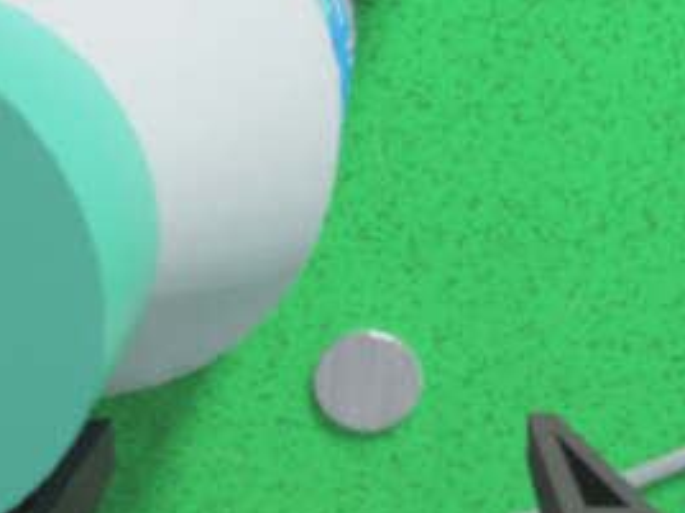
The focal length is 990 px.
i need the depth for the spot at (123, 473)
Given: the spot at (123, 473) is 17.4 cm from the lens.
17.4 cm.
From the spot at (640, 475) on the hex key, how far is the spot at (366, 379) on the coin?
4.9 cm.
